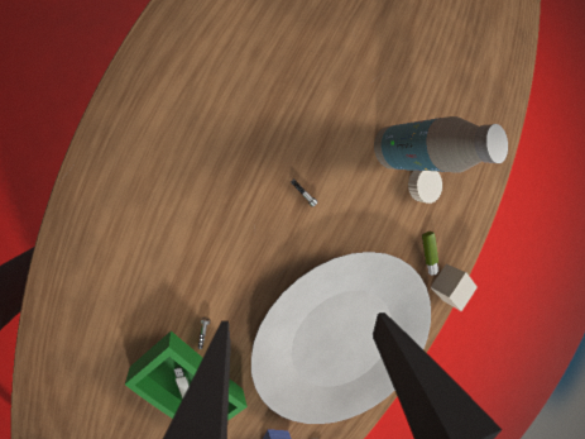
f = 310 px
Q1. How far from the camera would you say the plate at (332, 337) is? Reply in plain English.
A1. The camera sees the plate at (332, 337) at a depth of 35.7 cm.

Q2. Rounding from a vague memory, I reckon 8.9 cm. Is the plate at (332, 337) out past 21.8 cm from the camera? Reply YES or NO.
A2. YES

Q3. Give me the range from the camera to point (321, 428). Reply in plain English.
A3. The range from the camera to point (321, 428) is 38.8 cm.

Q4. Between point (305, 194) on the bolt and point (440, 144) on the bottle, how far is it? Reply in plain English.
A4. The direct distance between point (440, 144) on the bottle and point (305, 194) on the bolt works out to 14 cm.

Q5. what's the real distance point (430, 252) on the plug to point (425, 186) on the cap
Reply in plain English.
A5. Taking depth into account, point (430, 252) on the plug and point (425, 186) on the cap are 8.4 cm apart.

